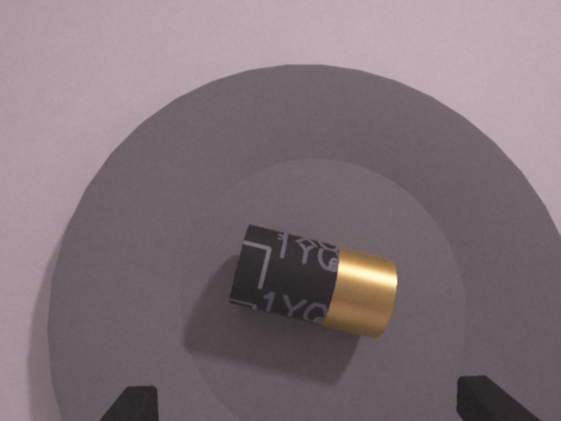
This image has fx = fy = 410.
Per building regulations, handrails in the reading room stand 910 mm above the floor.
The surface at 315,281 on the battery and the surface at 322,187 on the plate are 63 mm apart.
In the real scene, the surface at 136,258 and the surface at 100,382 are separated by 49 mm, point to point.
